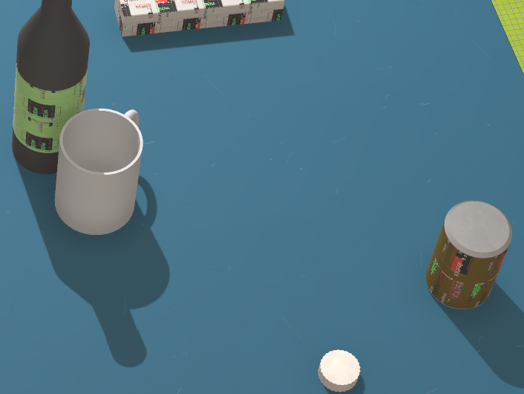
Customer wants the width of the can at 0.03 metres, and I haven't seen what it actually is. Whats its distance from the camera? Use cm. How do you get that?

Real size ≈ 7.2 cm
Endpoints: (436, 243), (500, 266)
Apparent size = √((500 - 436)² + (266 - 243)²) = 68 px
Focal length ≈ 1970 px
Distance from the camera = focal length · real size / apparent size = 1970 · 7.2 / 68 = 208.6 cm
